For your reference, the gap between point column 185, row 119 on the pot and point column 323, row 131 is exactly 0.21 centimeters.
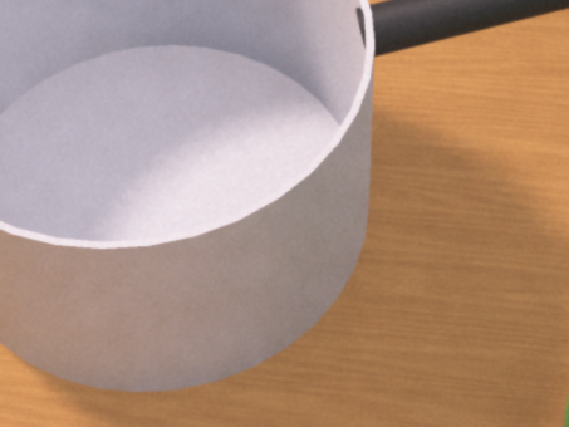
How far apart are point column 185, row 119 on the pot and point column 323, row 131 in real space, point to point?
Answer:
It looks closer to 6.6 centimeters, so I'd double-check that 0.21 centimeters.
